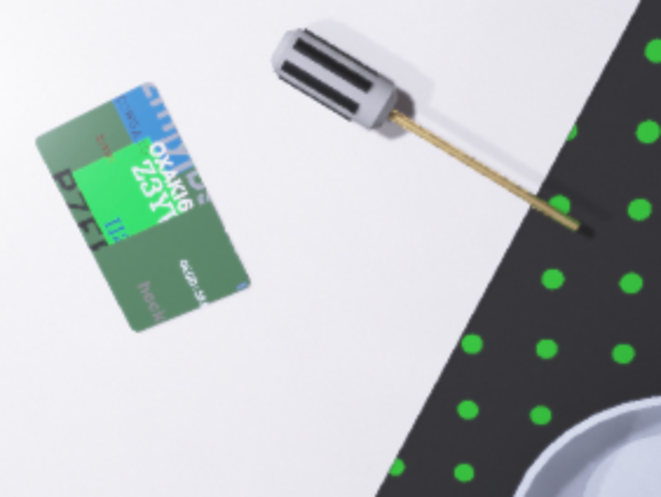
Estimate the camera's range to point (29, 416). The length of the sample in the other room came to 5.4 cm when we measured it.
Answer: approx. 48.6 cm
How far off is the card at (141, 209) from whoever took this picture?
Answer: approx. 45.1 cm
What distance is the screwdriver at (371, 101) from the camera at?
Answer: approx. 41 cm
